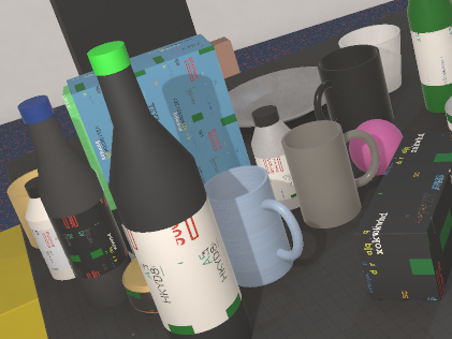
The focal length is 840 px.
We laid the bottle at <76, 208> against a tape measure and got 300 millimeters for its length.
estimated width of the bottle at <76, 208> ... 74 millimeters
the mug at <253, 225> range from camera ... 1058 millimeters
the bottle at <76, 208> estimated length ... 300 millimeters
